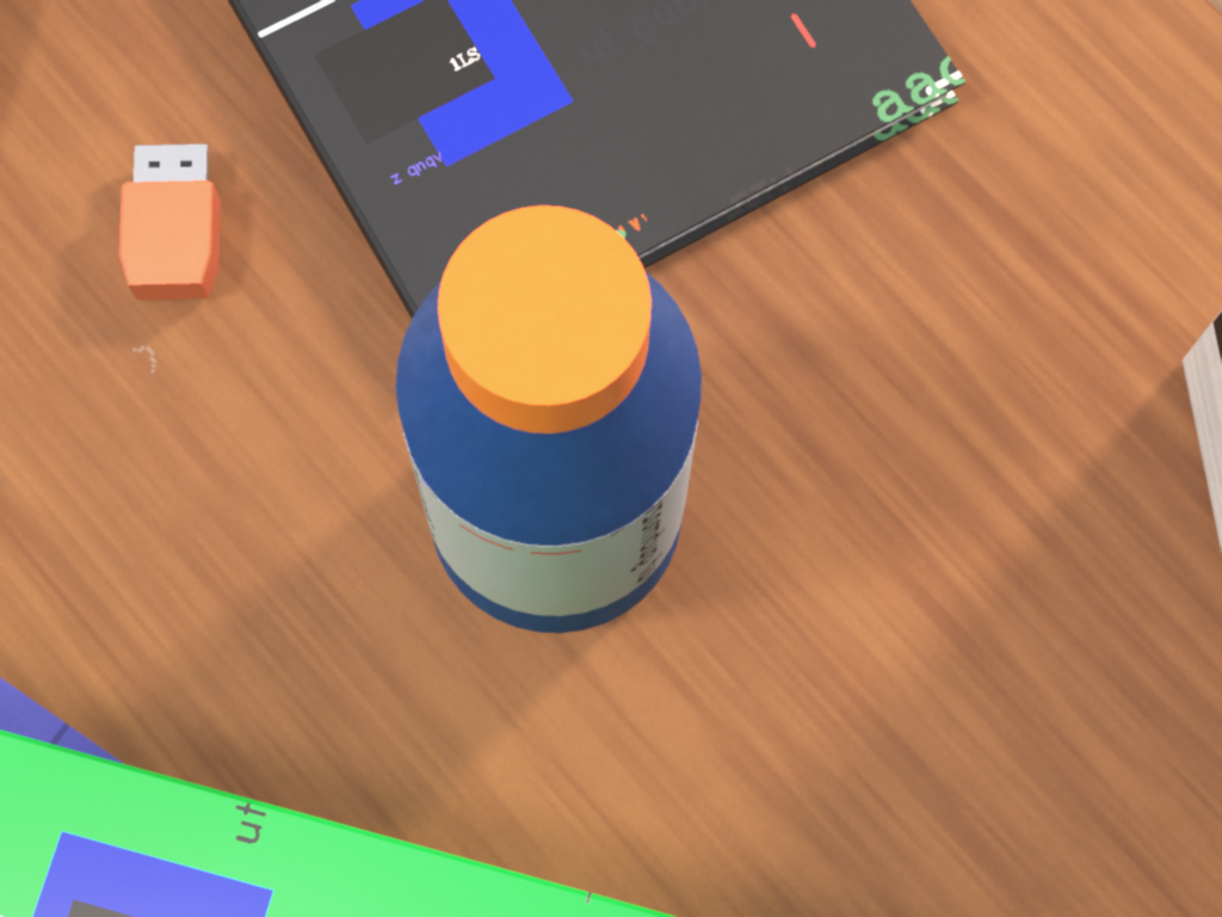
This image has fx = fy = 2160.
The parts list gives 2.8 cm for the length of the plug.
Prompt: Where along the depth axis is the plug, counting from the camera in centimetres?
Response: Approximately 37.4 cm.

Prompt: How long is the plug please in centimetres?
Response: 2.8 cm.

